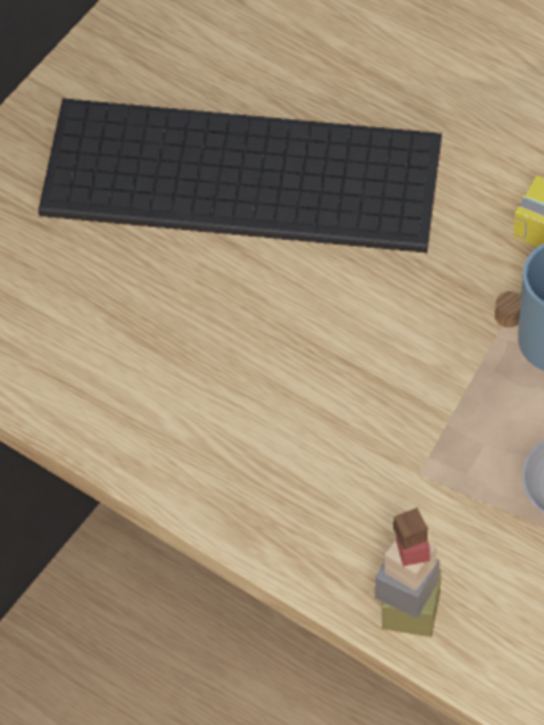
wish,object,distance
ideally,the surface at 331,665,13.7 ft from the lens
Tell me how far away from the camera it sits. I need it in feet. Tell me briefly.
I'd estimate 10.7 ft.
